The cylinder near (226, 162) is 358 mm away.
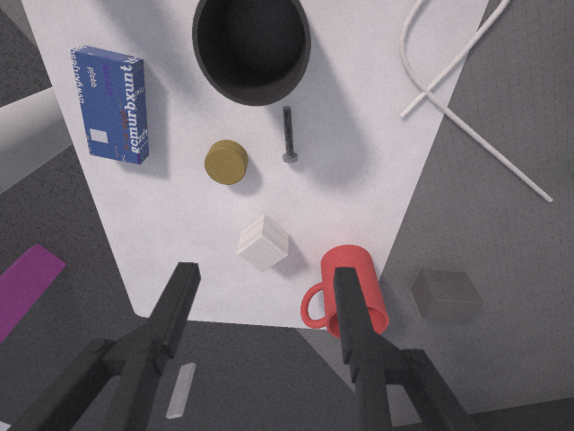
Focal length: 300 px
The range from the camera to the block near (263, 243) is 401 mm.
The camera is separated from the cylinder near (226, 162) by 358 mm.
